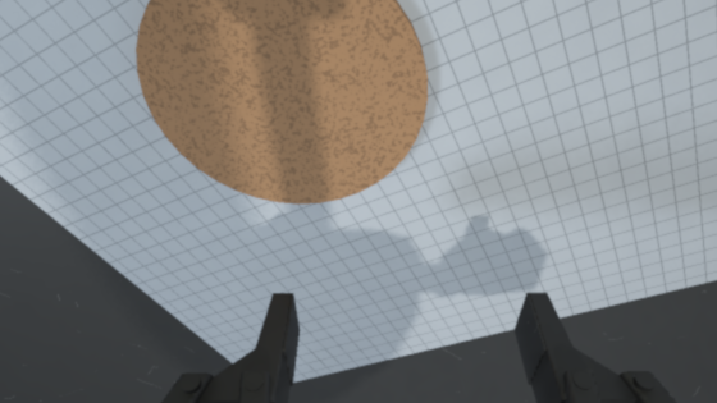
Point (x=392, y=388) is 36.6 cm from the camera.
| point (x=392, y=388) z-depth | 36.6 cm |
